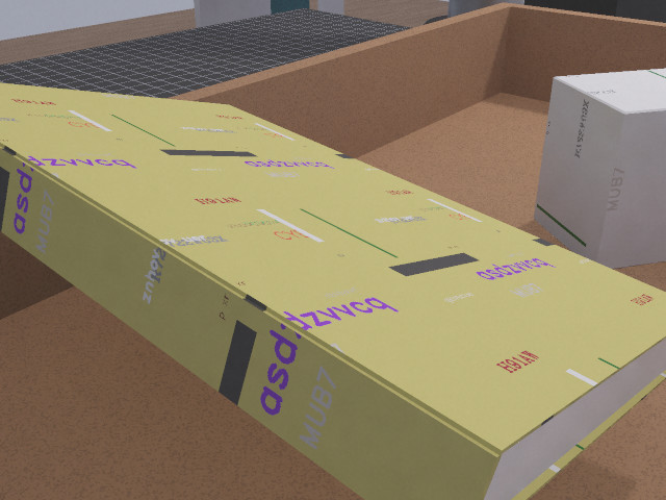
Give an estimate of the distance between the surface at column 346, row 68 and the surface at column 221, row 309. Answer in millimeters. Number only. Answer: 339
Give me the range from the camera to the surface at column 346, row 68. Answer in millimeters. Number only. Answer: 473
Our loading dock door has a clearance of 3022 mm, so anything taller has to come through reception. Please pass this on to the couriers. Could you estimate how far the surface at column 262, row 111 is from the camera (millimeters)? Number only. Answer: 426
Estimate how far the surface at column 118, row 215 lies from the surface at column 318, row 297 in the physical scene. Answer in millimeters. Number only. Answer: 54
